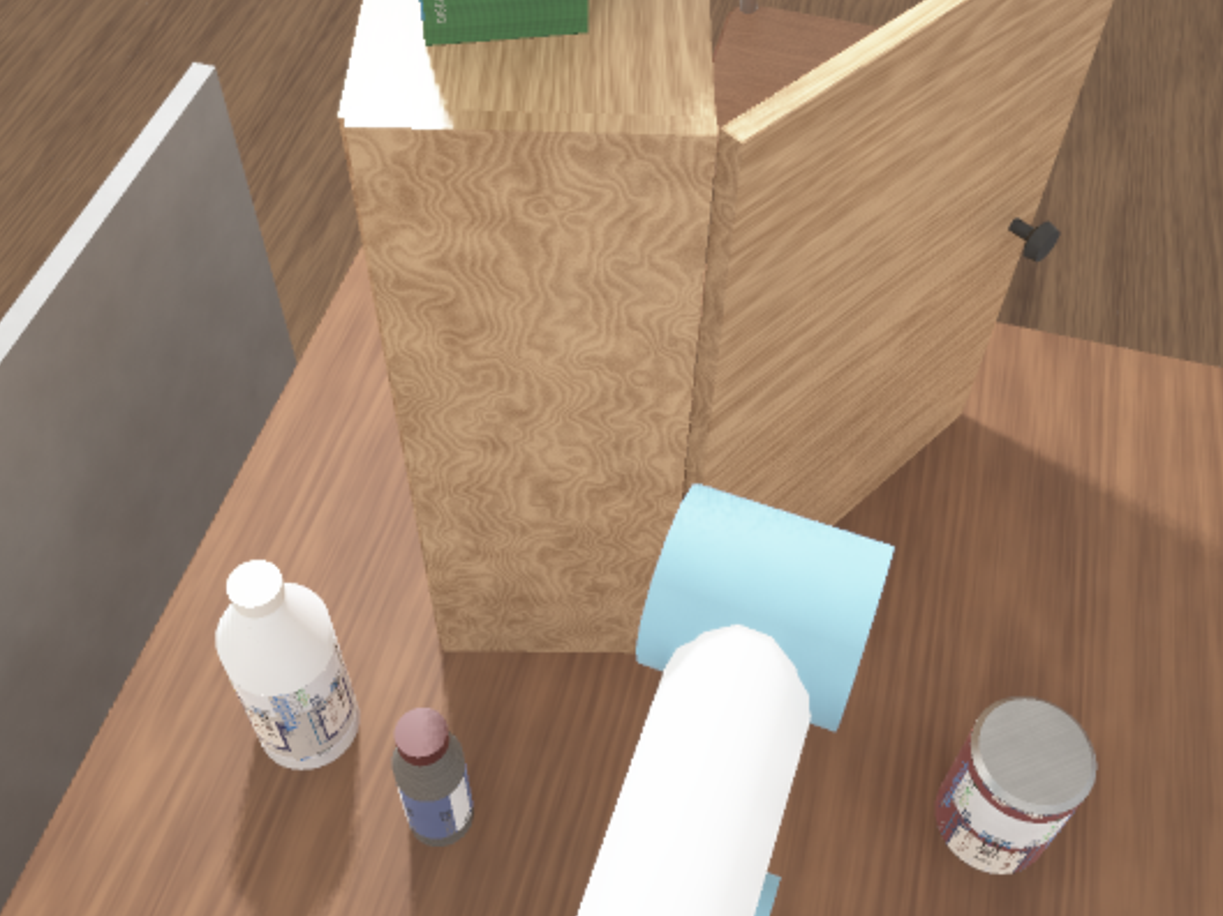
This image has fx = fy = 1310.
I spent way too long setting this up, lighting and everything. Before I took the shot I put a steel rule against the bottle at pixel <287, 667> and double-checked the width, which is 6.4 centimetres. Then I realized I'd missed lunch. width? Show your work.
True size ≈ 6.4 cm (as stated)
There's nothing to calculate: the width is 6.4 cm.
